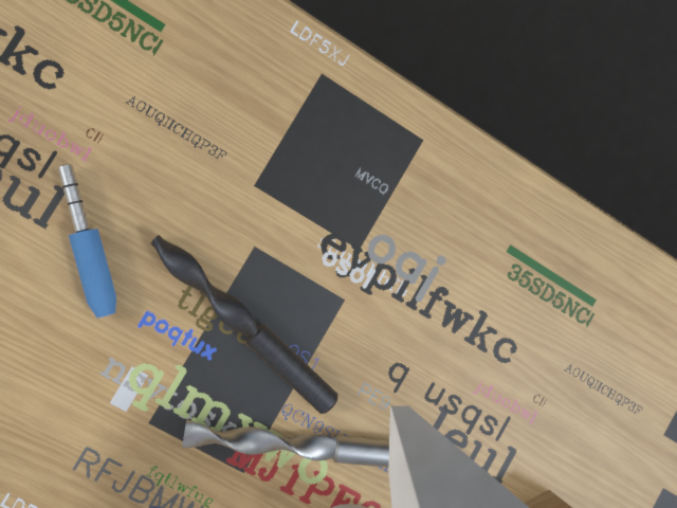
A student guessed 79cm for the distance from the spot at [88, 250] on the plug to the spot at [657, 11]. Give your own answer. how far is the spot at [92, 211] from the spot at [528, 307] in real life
21.3cm
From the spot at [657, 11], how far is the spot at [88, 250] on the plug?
66.7cm
